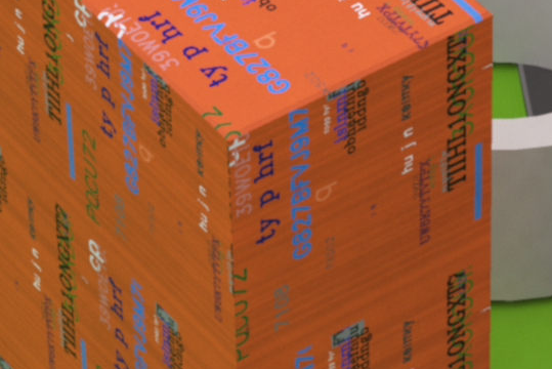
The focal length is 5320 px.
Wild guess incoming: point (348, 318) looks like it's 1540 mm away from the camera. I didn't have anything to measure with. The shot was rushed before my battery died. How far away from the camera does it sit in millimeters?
I'd estimate 1040 mm.
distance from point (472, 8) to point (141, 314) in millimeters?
It's about 97 mm.
